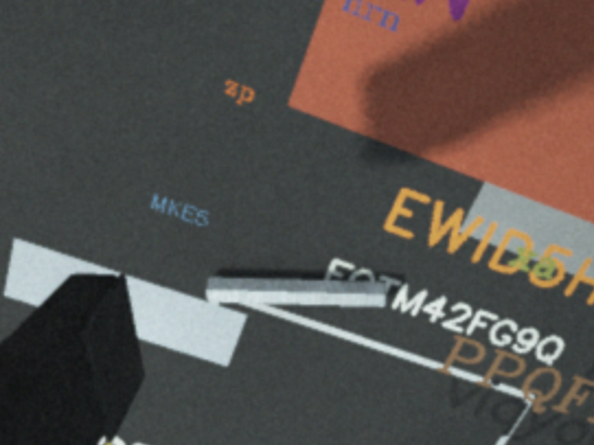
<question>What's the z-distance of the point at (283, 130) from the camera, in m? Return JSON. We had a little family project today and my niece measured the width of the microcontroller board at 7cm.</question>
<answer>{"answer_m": 0.176}</answer>
